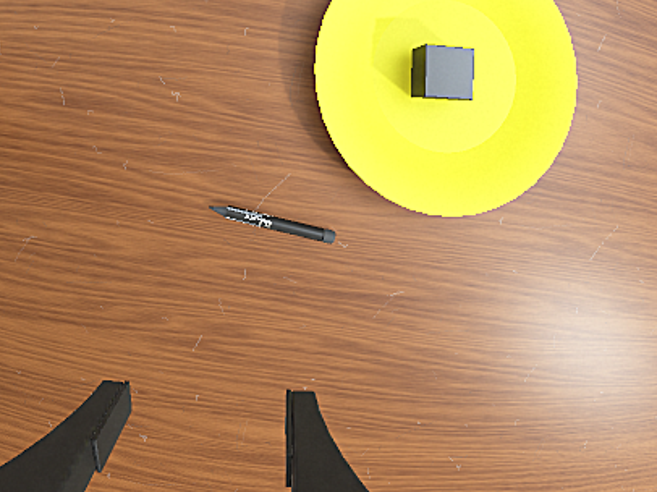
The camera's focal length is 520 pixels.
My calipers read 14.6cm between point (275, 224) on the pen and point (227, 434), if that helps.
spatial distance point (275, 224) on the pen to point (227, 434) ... 14.6cm
